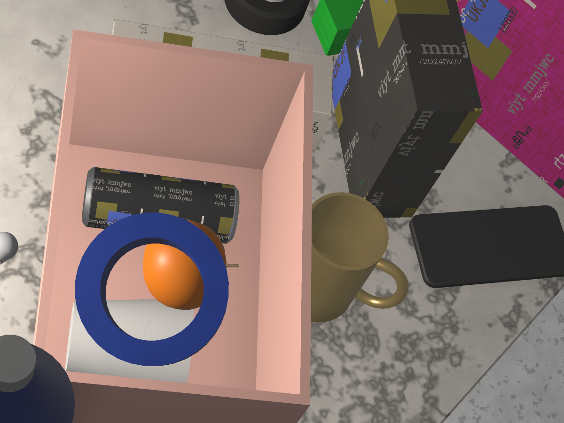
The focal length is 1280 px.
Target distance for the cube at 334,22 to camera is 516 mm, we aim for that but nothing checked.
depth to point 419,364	1151 mm
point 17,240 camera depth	1120 mm
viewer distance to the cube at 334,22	1257 mm
